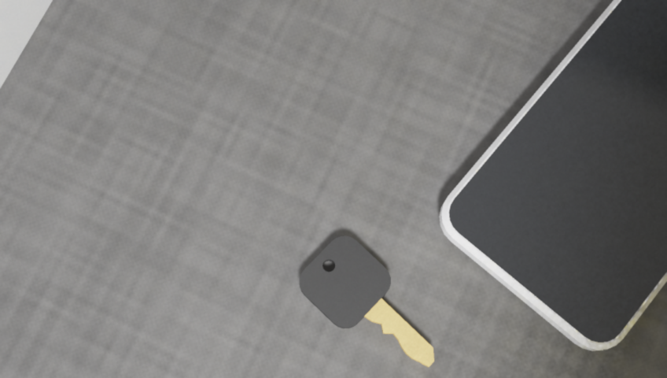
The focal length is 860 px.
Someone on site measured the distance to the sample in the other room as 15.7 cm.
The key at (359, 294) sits 26.8 cm from the camera.
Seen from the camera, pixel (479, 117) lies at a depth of 28.7 cm.
